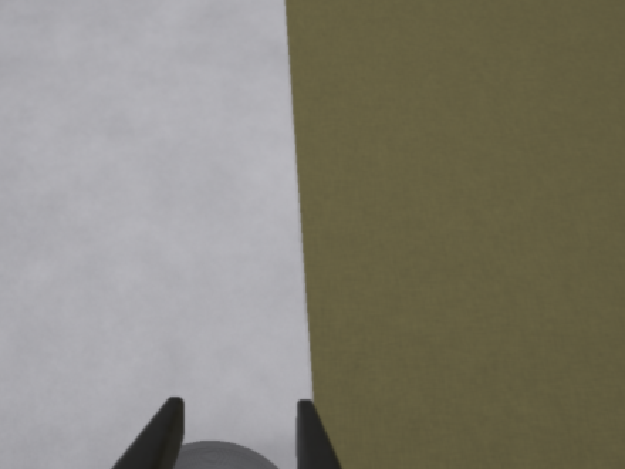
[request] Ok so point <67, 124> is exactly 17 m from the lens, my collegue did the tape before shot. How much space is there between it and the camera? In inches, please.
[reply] It looks closer to 17.2 inches, so I'd double-check that 17 m.
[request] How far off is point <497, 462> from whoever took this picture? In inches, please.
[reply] 42.7 inches.
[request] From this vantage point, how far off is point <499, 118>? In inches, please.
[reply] 60.6 inches.
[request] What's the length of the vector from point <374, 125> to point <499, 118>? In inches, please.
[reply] 11.3 inches.
